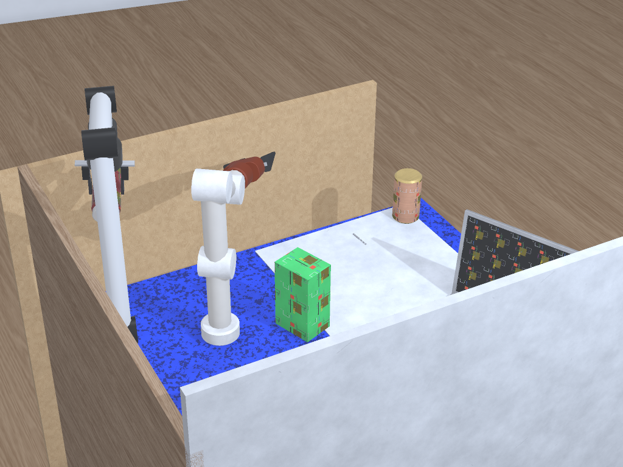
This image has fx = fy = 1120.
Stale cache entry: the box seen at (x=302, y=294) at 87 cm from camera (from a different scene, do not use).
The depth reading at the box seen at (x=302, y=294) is 228 cm.
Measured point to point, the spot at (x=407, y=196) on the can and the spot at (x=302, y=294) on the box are 50 cm apart.
